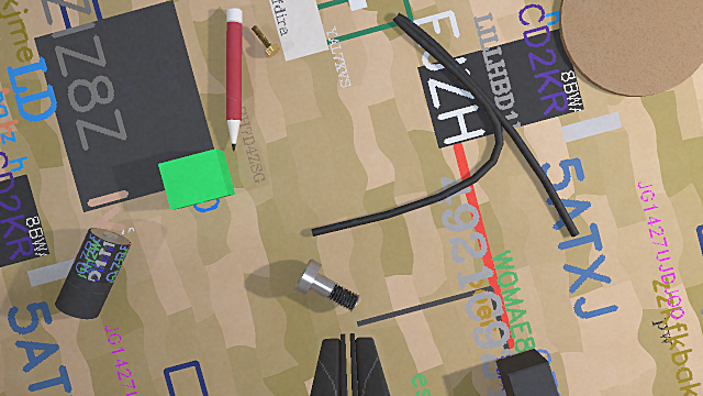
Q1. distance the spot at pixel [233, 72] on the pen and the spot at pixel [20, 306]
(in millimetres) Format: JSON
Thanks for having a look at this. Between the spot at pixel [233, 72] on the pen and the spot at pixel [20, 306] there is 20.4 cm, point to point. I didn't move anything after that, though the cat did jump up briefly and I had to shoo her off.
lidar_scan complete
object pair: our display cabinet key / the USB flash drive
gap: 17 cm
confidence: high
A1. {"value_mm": 204}

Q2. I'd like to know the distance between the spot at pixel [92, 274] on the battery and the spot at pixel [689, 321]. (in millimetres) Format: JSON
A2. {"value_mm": 372}

